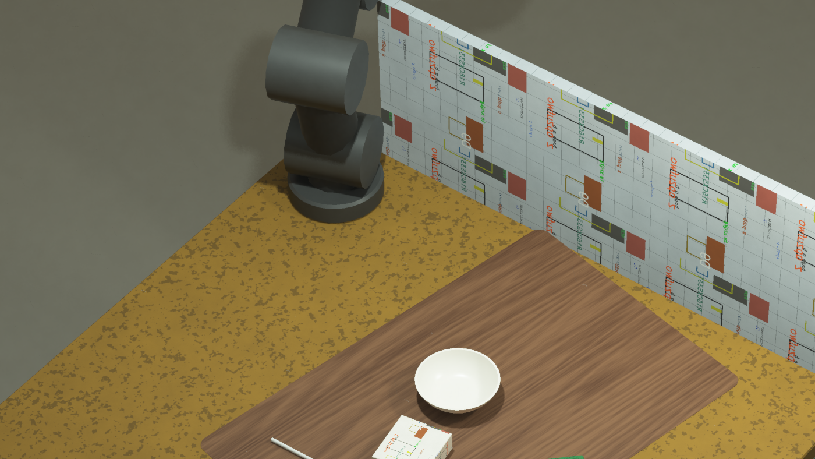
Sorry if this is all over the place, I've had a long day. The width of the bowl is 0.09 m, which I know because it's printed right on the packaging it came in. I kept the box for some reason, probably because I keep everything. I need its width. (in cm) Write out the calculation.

Real size ≈ 9.0 cm (from the question)
Answer: 9.0 cm
